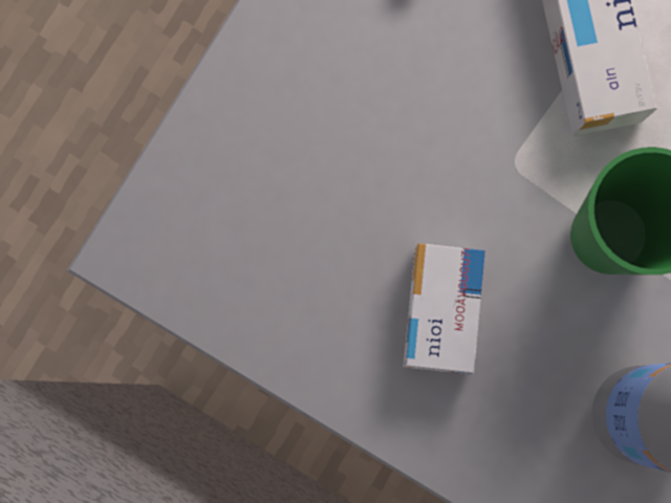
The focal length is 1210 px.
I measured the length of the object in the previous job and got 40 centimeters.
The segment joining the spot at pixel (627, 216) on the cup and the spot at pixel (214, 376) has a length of 84.4 centimeters.
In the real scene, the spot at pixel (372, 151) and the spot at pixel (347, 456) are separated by 80 centimeters, point to point.
